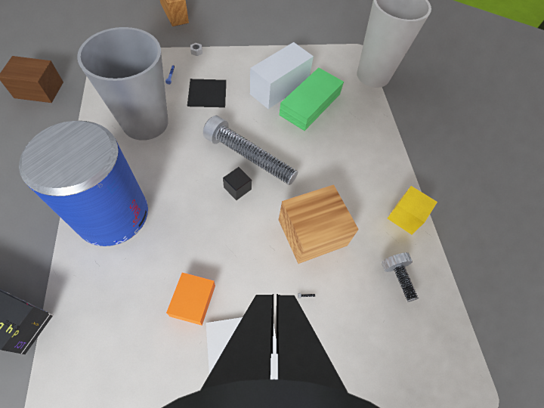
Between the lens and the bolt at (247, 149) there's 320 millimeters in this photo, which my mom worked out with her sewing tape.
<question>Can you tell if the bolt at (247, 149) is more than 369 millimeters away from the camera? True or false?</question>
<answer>false</answer>
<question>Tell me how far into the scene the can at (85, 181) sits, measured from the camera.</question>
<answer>212 millimeters</answer>
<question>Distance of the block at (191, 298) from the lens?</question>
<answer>256 millimeters</answer>
